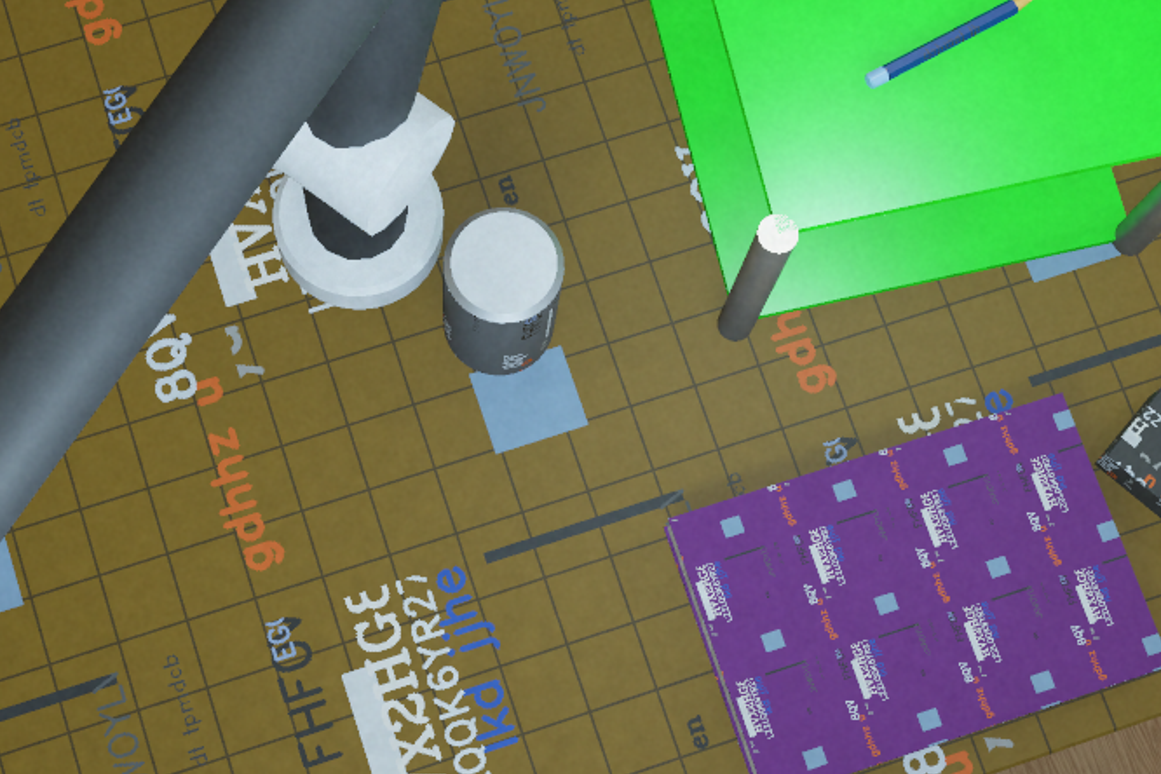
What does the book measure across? Measured across, the book comes to 166 mm.
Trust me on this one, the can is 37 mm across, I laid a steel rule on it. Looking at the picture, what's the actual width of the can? The physical width of the can comes out to 37 mm.
